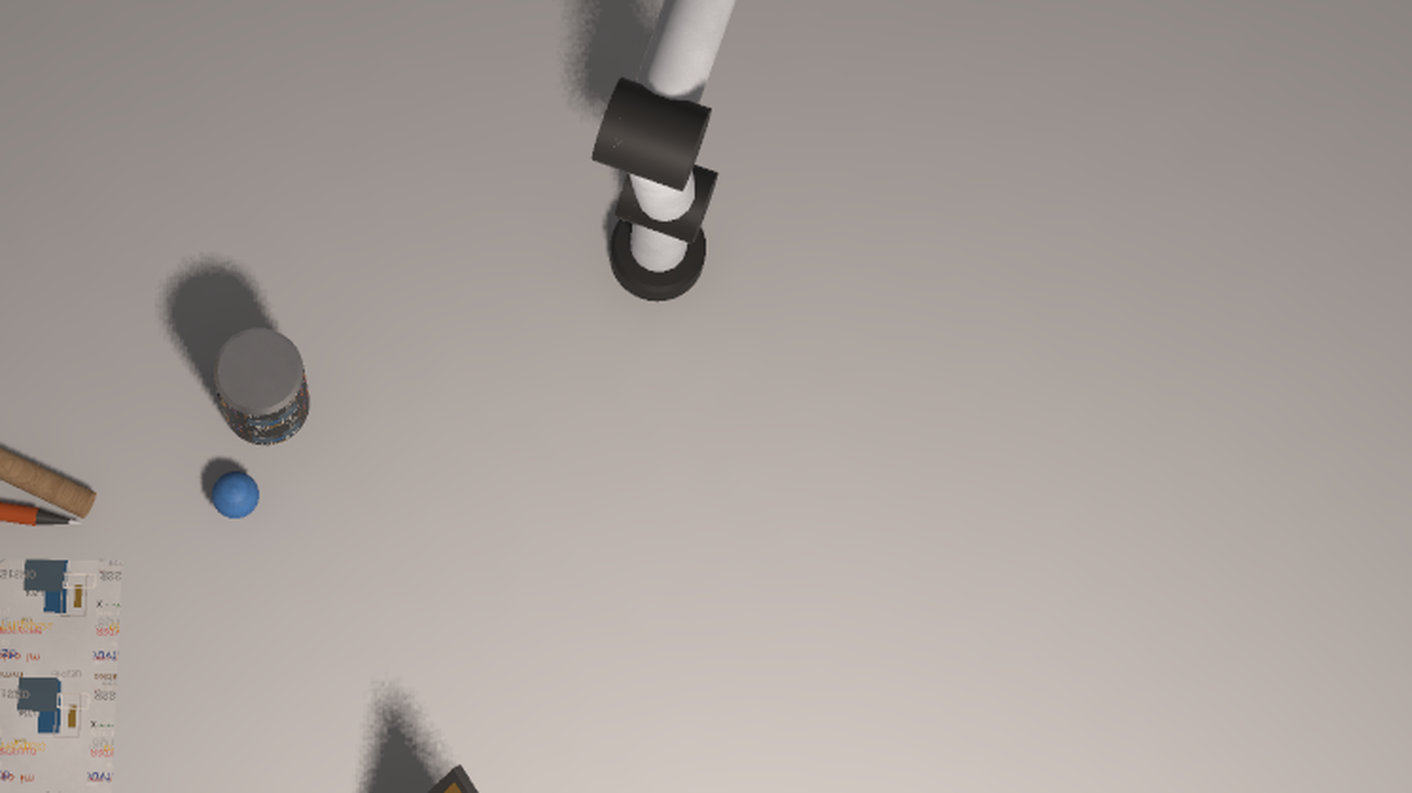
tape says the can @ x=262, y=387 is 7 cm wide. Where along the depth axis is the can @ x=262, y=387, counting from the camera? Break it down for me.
Physical span ≈ 7.0 cm (from the question)
Endpoints: (221, 398), (303, 375)
Apparent span = sqrt((303 - 221)^2 + (398 - 375)^2) = 85 px
Focal length ≈ 3560 px
Distance = focal length * physical span / apparent span = 3560 * 7.0 / 85 = 293.2 cm
